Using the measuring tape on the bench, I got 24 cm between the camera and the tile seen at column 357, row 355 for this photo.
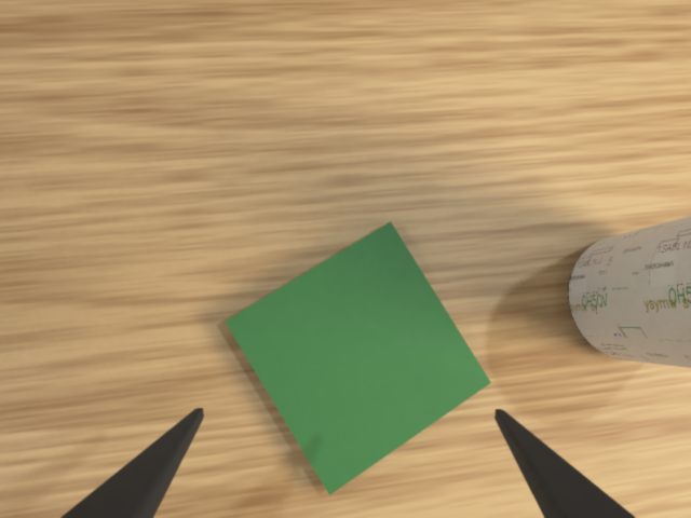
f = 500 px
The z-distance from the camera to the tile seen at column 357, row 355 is 24 cm.
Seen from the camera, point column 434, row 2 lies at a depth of 27.8 cm.
